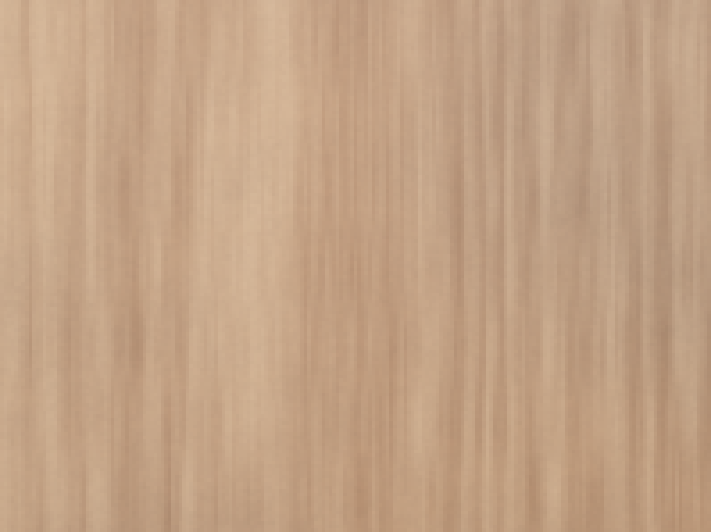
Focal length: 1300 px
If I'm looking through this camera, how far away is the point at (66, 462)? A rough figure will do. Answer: 16 centimetres
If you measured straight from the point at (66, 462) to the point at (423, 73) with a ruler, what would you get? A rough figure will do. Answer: 6 centimetres
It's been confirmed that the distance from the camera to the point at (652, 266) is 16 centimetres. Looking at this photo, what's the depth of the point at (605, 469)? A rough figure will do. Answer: 16 centimetres
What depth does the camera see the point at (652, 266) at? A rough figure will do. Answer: 16 centimetres
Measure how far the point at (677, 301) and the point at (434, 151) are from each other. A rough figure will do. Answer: 4 centimetres
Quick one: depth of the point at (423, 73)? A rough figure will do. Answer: 16 centimetres
